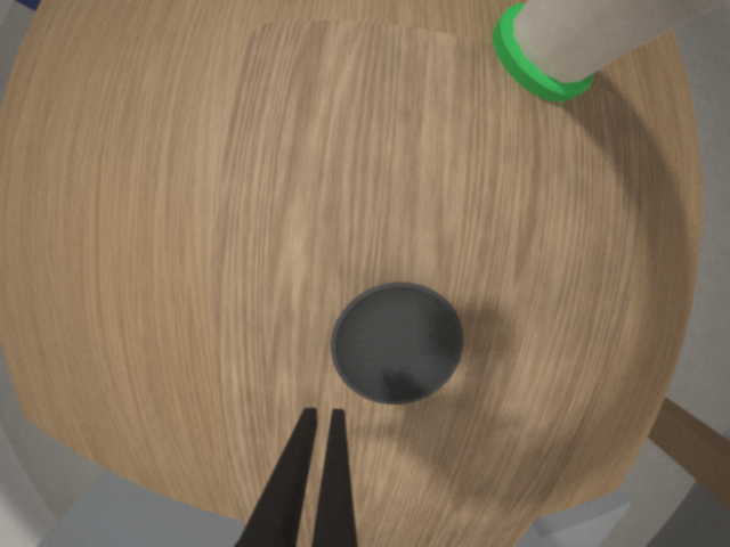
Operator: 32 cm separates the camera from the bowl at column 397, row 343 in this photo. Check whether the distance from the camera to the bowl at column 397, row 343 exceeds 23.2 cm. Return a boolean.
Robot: true
